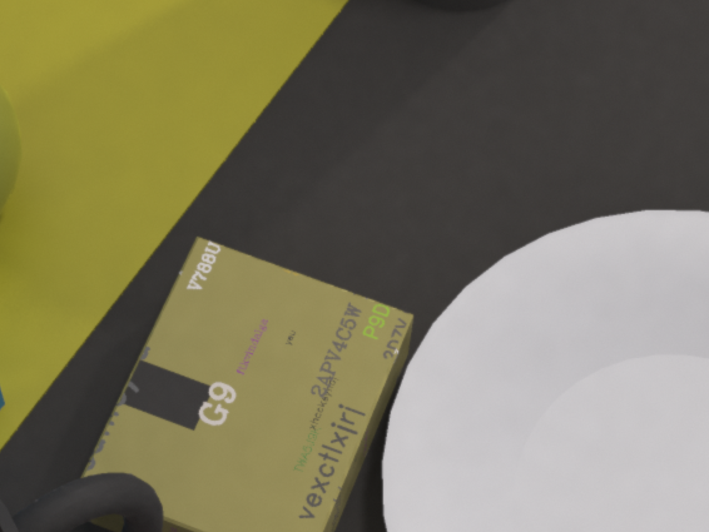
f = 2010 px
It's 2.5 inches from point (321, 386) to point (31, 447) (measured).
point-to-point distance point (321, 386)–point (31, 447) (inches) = 2.5
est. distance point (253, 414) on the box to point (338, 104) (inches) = 3.5
